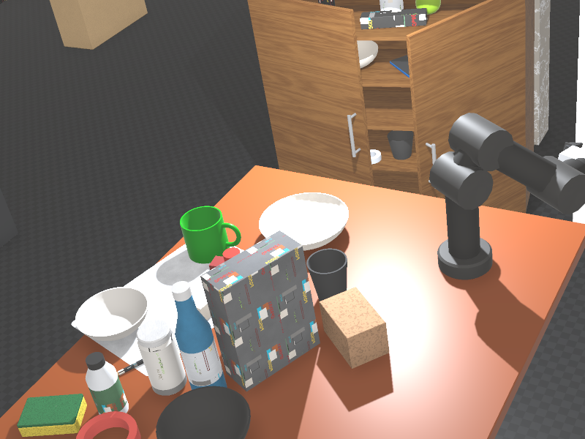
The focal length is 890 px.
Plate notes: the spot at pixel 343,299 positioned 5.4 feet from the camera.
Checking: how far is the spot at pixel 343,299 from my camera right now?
5.4 feet.

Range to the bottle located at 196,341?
4.9 feet.

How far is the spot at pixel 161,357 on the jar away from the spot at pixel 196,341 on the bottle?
0.3 feet.

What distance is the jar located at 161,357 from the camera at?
5.1 feet.

